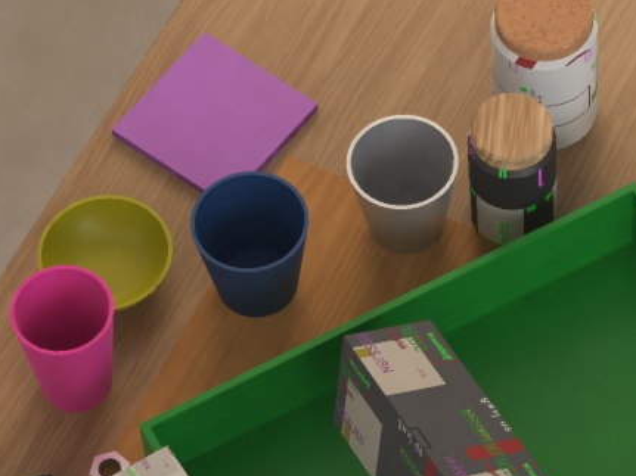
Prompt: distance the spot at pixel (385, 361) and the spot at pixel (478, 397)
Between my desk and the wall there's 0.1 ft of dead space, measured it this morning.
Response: 0.2 ft.

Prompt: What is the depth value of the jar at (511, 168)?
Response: 9.7 ft.

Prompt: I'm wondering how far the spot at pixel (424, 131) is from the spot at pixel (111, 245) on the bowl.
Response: 0.8 ft.

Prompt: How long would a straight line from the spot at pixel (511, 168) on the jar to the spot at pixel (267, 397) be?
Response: 0.8 ft.

